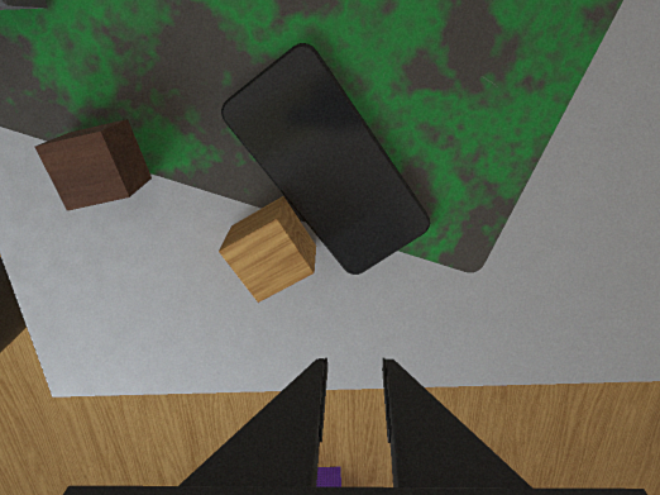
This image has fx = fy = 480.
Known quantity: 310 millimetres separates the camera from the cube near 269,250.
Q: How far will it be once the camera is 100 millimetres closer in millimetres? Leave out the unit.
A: 210
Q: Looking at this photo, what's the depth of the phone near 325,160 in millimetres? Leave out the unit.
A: 323
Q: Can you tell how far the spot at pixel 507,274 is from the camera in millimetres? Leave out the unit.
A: 367
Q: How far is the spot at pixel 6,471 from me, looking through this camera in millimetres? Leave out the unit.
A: 1343
